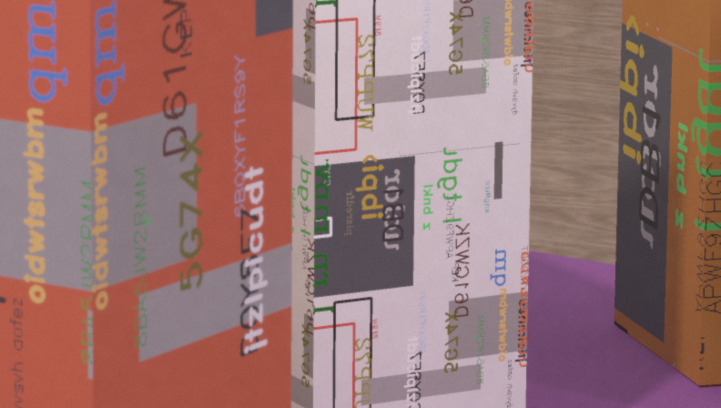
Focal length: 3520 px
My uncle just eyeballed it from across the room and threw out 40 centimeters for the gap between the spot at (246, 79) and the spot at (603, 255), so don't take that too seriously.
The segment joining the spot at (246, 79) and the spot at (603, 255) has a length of 279.4 centimeters.
